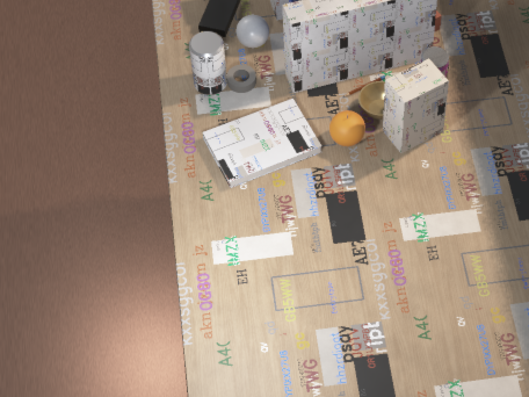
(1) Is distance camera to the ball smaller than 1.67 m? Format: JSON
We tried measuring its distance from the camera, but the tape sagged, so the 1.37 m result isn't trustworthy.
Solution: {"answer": false}
